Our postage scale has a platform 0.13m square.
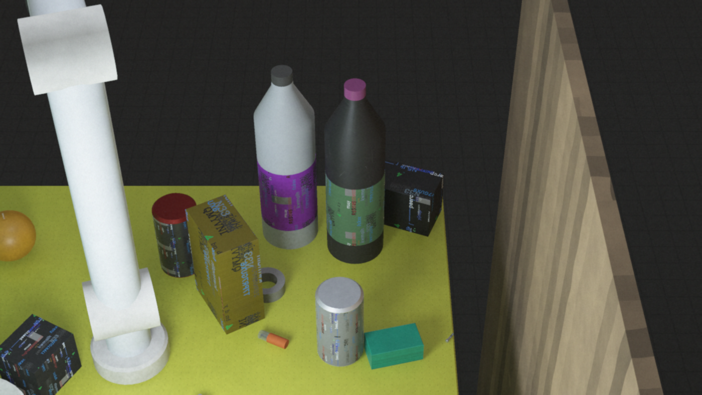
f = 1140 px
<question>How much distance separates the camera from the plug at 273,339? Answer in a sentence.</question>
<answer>The plug at 273,339 has a depth from the camera of 1.63m.</answer>
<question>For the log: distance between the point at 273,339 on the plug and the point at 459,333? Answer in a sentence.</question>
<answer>Measured in 3D, the distance from the point at 273,339 on the plug to the point at 459,333 is 1.07m.</answer>
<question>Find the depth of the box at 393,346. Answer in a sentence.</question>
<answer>The camera sees the box at 393,346 at a depth of 1.59m.</answer>
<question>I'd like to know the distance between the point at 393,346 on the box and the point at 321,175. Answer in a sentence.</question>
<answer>The Euclidean distance from the point at 393,346 on the box to the point at 321,175 measures 1.47m.</answer>
